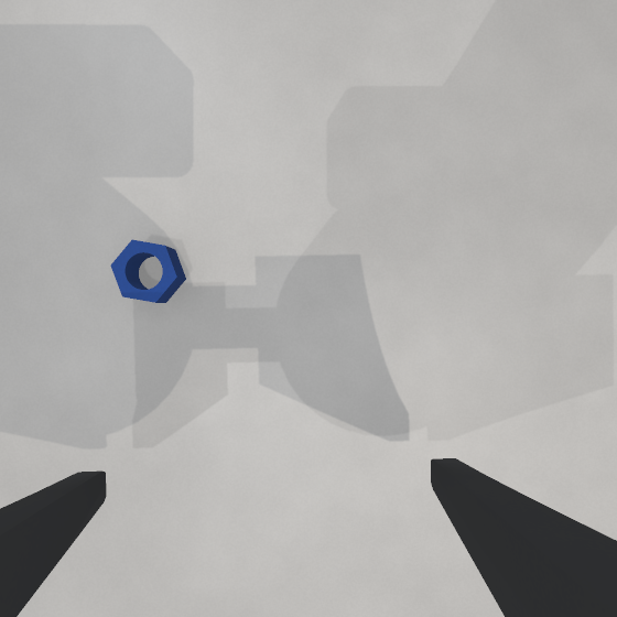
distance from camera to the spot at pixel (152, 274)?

134 millimetres.

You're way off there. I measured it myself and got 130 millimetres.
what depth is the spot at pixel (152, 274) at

130 millimetres.

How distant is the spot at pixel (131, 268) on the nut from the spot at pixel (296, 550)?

113 millimetres.

